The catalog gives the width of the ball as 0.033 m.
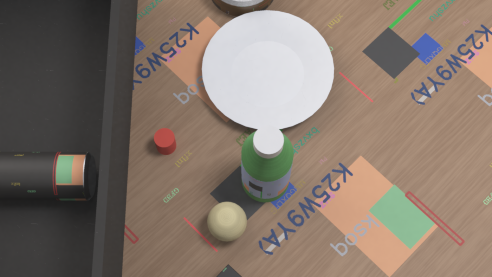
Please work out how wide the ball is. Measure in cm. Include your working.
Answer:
Actual span ≈ 3.3 cm, as given
Answer: 3.3 cm
